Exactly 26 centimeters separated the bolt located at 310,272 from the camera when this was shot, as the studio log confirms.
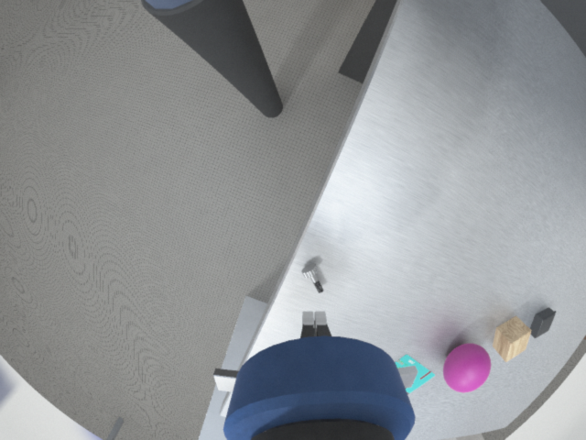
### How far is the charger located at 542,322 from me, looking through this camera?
28 centimeters

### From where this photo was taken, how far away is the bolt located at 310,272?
26 centimeters

